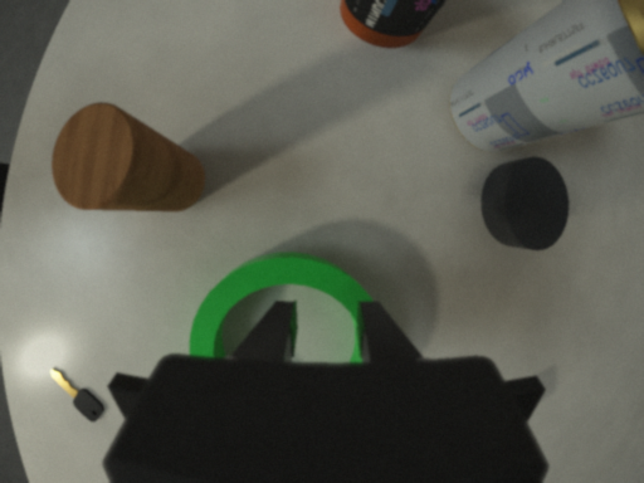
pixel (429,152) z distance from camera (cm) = 17.9
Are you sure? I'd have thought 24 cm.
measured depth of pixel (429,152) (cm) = 17.9
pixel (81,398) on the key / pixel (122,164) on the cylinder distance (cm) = 18.8
